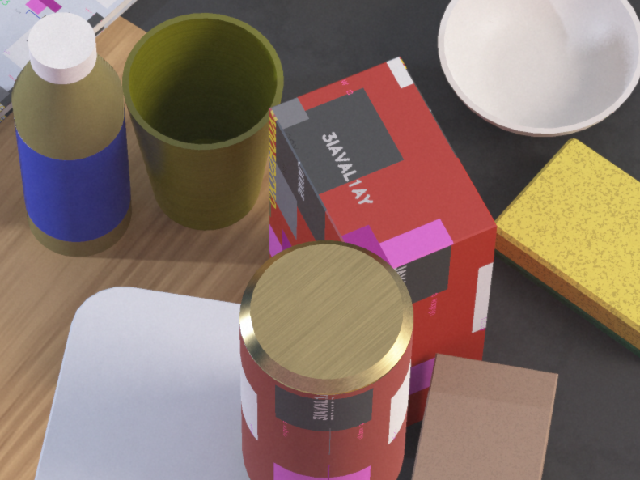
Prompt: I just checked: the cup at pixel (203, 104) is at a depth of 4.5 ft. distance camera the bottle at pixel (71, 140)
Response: 4.2 ft

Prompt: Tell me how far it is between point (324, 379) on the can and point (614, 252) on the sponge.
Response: 1 ft

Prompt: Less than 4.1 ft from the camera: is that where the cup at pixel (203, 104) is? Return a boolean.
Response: false

